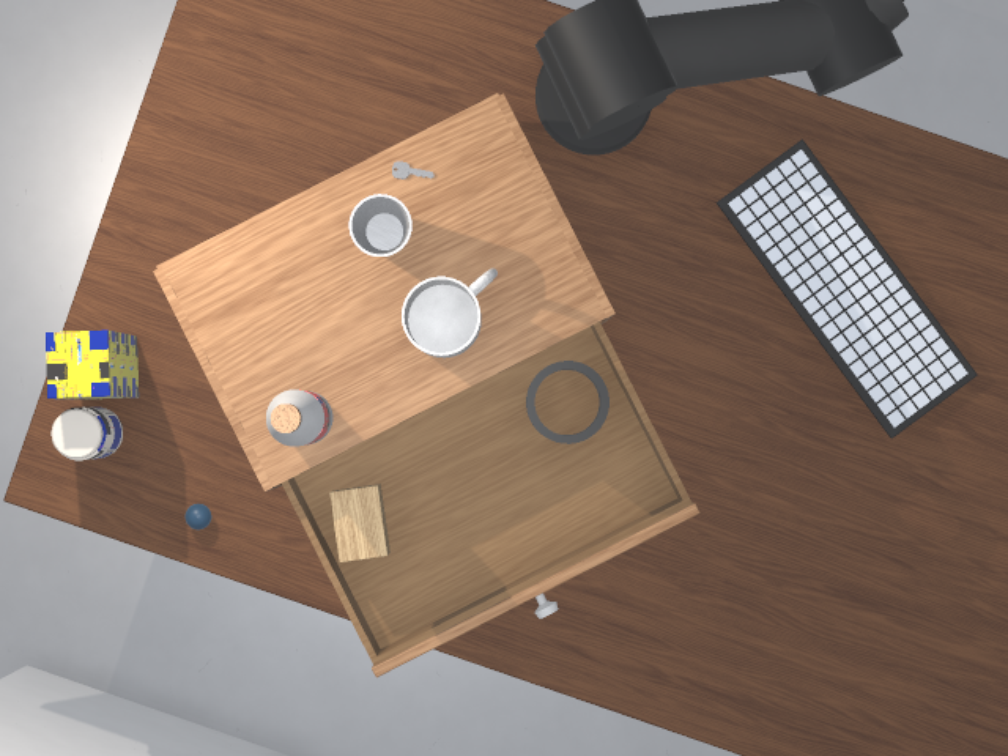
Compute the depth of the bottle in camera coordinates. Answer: 216 cm
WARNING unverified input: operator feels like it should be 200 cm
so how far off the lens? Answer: 216 cm
